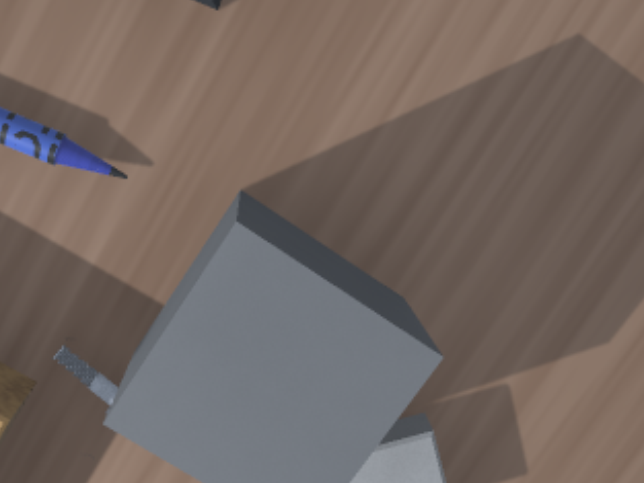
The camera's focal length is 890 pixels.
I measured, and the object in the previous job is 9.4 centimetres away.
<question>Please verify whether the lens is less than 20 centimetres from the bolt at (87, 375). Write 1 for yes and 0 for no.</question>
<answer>0</answer>
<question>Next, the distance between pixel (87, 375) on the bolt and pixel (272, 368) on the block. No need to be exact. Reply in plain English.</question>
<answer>approx 8 centimetres</answer>
